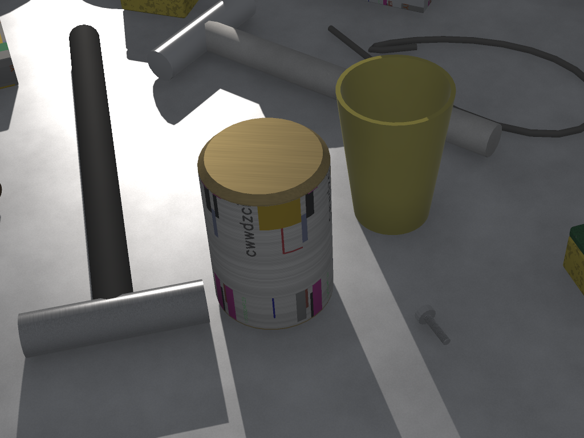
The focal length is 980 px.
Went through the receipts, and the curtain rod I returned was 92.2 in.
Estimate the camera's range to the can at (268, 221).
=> It's roughly 20.7 in from the lens.
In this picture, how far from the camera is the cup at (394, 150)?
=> It's roughly 23.1 in from the lens.
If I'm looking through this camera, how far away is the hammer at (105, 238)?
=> Its depth is about 24.4 in.
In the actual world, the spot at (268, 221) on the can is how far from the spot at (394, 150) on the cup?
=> Somewhere around 4.1 in.
